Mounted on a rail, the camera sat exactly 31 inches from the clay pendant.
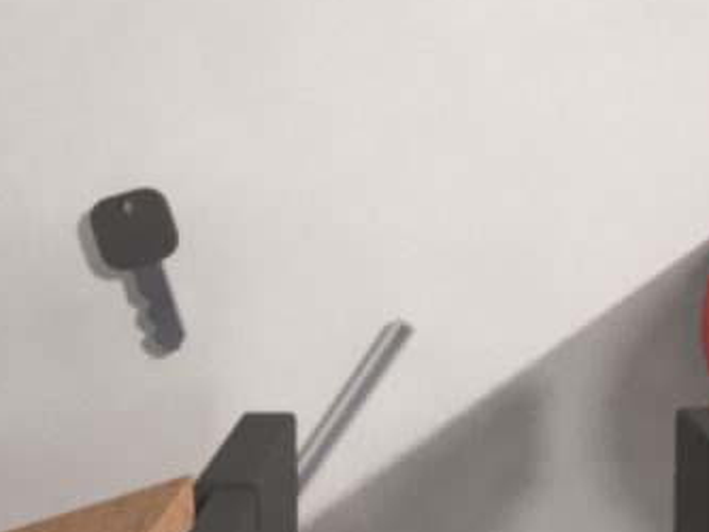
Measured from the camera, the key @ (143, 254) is 8.3 inches away.
